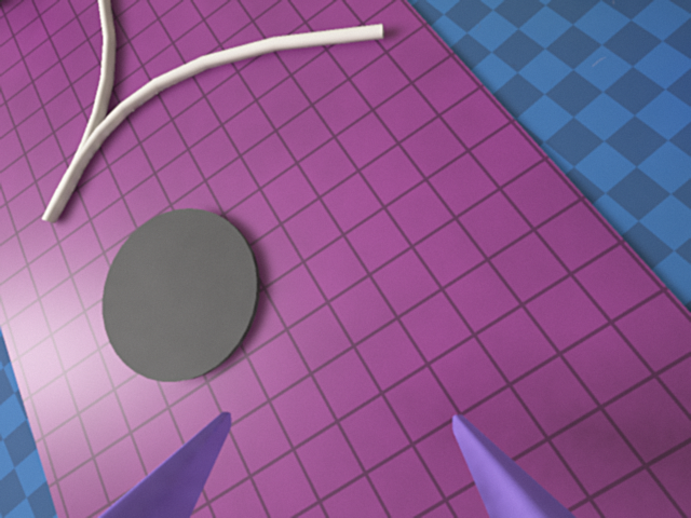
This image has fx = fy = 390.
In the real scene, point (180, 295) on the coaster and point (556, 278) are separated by 16.9 cm, point to point.
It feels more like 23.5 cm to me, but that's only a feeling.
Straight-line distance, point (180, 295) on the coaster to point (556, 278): 16.9 cm.
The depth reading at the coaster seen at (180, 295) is 18.9 cm.
